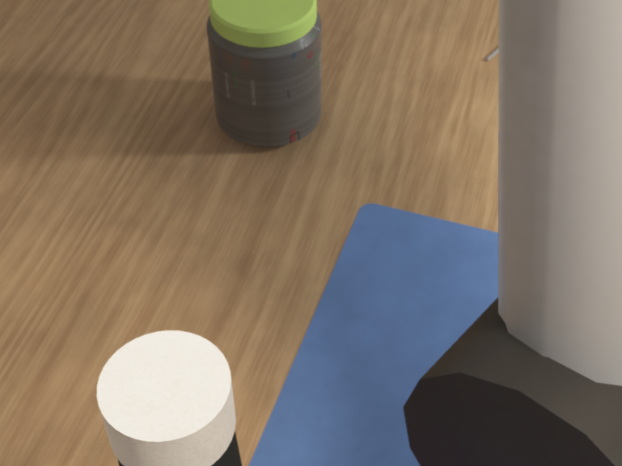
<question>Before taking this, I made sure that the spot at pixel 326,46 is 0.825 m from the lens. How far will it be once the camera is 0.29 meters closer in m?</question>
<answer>0.535 meters</answer>
